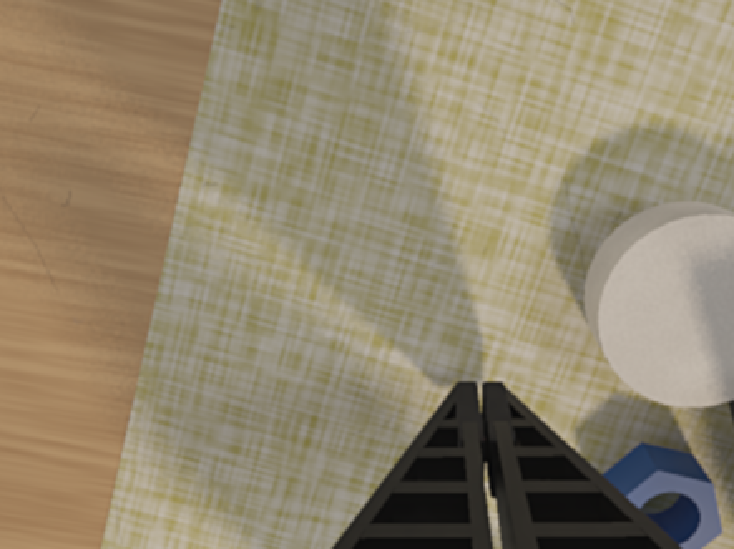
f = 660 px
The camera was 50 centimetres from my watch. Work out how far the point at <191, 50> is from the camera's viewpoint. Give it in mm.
156mm
